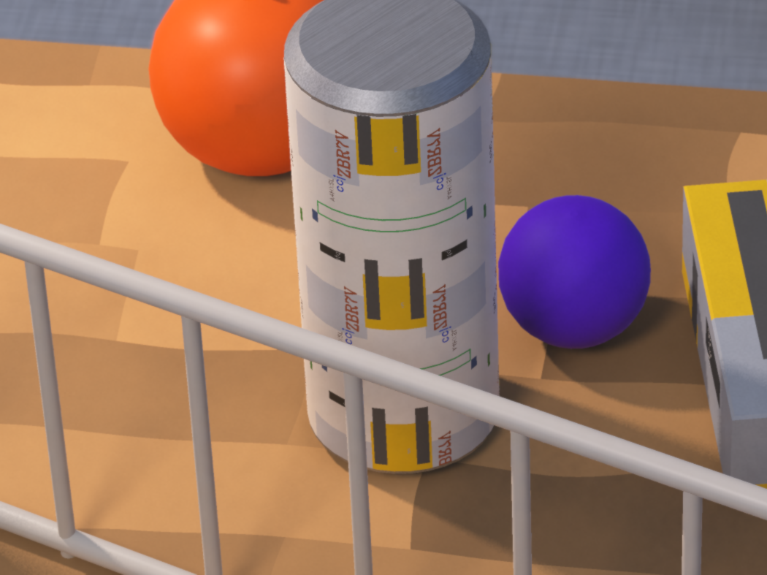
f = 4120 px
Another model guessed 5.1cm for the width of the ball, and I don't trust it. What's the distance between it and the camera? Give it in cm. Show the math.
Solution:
Physical size ~ 4.2 cm
Endpoints: (498, 271), (650, 271)
Apparent size = 650 - 498 = 152 px
Distance = focal length * physical size / apparent size = 4120 * 4.2 / 152 = 113.8 cm
